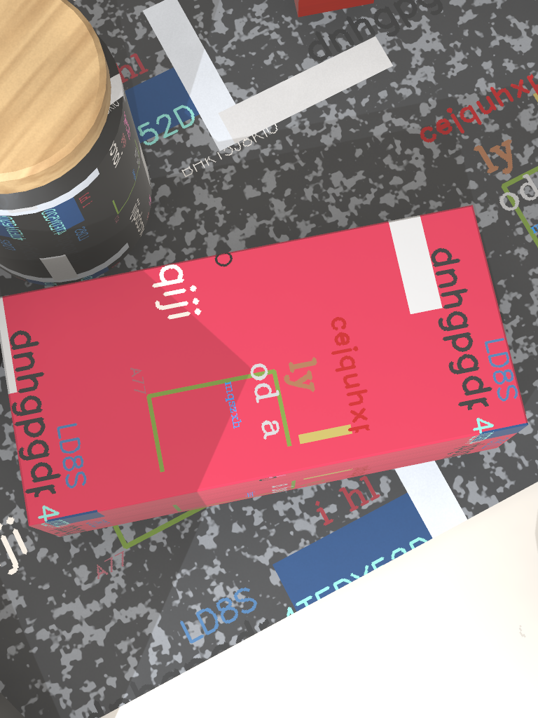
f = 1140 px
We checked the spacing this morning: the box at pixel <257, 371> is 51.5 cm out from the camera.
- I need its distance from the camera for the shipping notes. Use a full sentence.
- The distance between the lens and the box at pixel <257, 371> is 51.5 cm.
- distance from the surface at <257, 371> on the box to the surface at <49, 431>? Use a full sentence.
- The direct distance between the surface at <257, 371> on the box and the surface at <49, 431> works out to 9.7 cm.
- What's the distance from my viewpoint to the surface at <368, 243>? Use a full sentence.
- The z-distance from the camera to the surface at <368, 243> is 52.8 cm.
